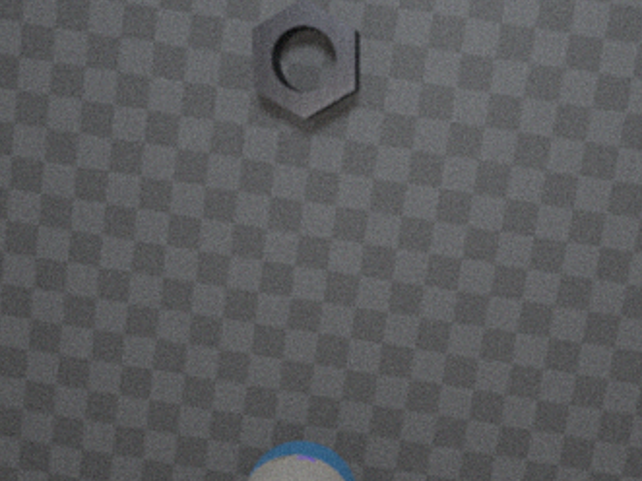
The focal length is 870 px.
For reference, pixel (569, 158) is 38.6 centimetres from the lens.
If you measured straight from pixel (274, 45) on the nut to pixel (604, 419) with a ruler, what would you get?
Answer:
23 centimetres
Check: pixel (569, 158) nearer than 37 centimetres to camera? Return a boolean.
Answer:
false
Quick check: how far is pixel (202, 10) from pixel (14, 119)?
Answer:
10.2 centimetres
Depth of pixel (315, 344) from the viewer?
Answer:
41.5 centimetres
